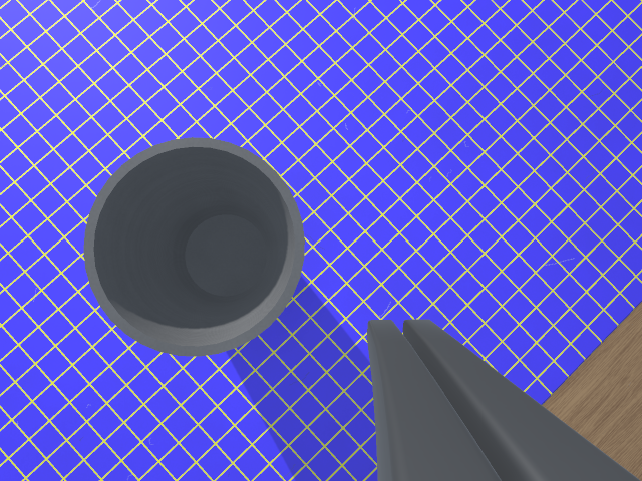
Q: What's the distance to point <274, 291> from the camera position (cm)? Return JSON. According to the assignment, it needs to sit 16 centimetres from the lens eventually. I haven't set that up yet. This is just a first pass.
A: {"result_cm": 13.4}
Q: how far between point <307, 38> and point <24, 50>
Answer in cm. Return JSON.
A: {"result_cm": 14.7}
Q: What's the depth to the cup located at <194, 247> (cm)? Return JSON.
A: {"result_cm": 19.2}
